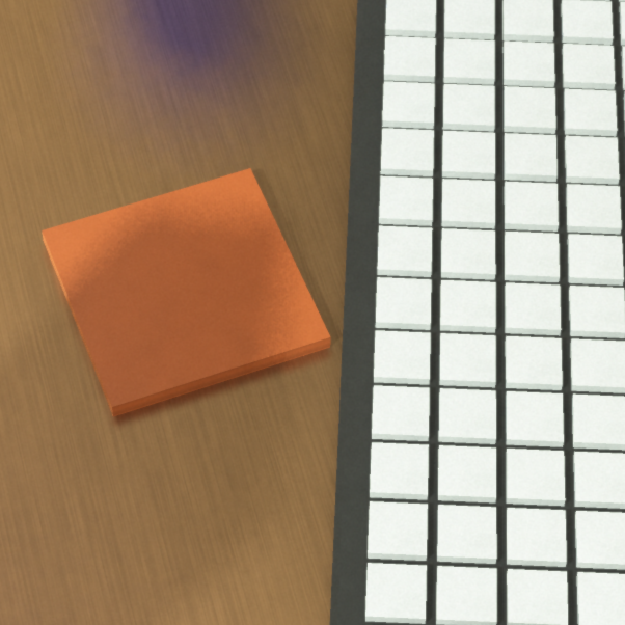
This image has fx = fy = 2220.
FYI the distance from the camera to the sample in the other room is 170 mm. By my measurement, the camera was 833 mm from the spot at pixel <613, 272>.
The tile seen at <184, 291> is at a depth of 844 mm.
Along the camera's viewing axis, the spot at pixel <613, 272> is 833 mm out.
